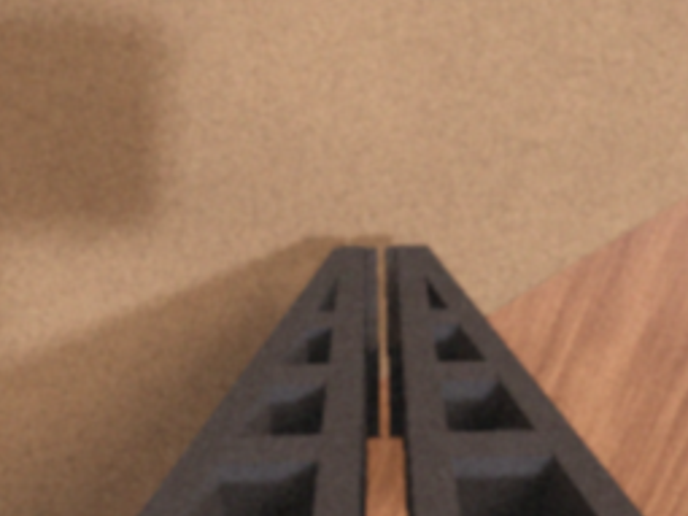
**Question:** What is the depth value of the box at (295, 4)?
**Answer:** 127 mm

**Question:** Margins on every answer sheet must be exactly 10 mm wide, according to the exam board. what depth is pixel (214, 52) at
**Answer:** 129 mm

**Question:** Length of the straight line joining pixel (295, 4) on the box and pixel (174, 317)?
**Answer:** 53 mm

